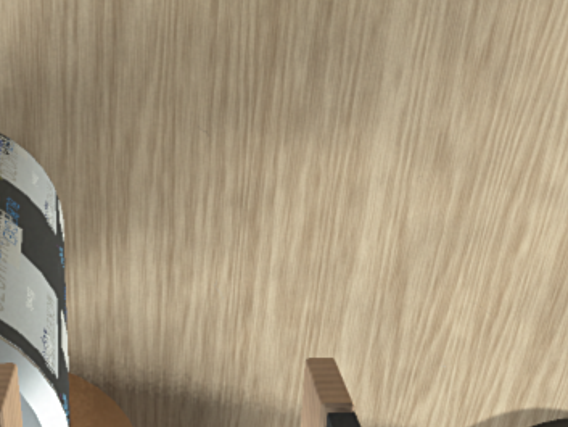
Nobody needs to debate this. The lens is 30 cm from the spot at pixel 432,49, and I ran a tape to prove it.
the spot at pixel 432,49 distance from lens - 30 cm.
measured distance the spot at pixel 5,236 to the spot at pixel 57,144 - 7.8 cm.
